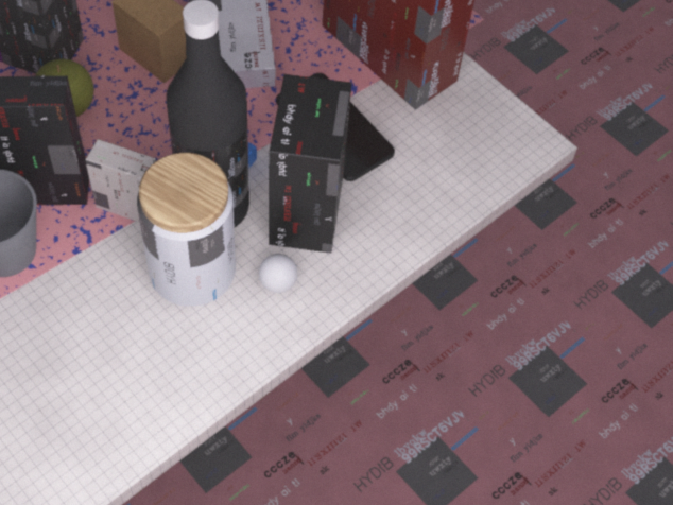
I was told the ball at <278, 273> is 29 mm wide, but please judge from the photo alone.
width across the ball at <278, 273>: 38 mm
